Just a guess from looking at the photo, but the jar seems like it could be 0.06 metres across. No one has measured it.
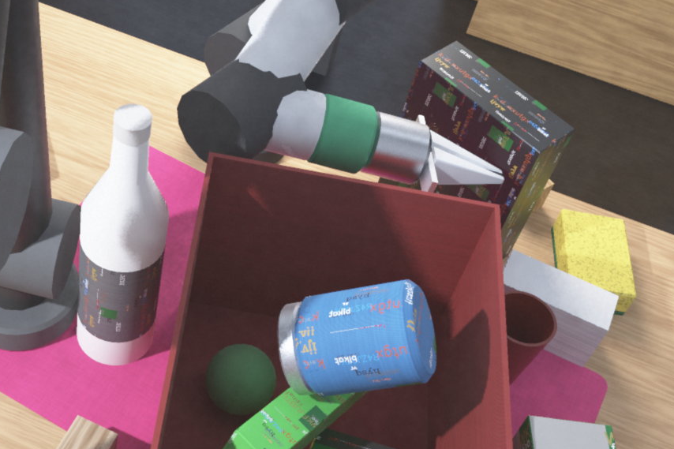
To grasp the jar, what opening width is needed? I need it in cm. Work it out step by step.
Depth ≈ 82.0 cm
Edge pixels: (347, 290), (364, 390)
Size in the image = √((364 - 347)² + (390 - 290)²) = 101 px
Focal length ≈ 1060 px
True size = depth · size in the image / focal length = 82.0 · 101 / 1060 = 7.8 cm
